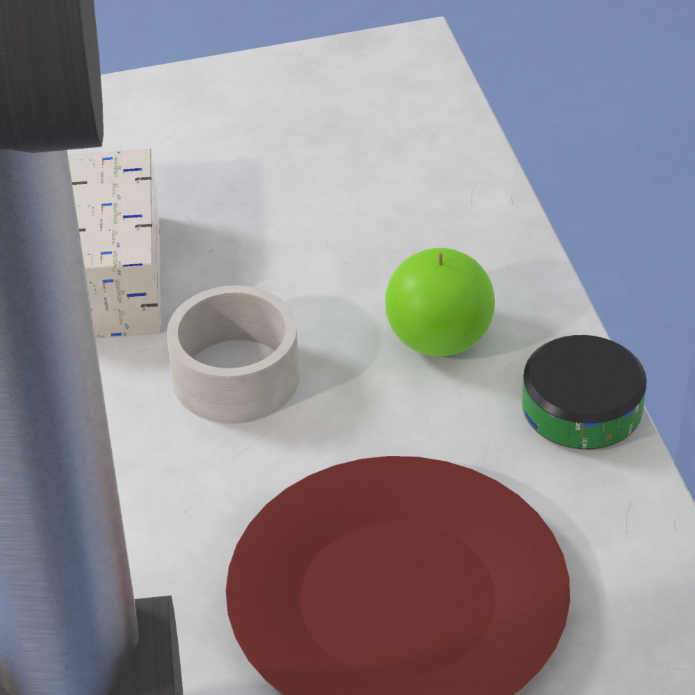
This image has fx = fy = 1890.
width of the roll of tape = 0.09 m.
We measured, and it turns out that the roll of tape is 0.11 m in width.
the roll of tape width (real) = 0.11 m.
